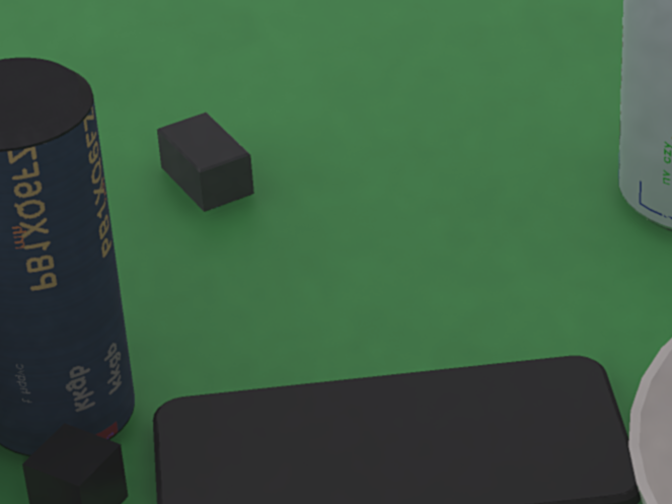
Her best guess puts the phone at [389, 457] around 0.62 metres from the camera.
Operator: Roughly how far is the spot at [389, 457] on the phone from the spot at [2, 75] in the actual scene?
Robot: 0.18 metres
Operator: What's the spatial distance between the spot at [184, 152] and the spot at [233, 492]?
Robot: 0.191 metres
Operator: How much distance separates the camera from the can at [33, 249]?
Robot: 0.669 metres
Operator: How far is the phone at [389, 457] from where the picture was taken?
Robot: 0.705 metres
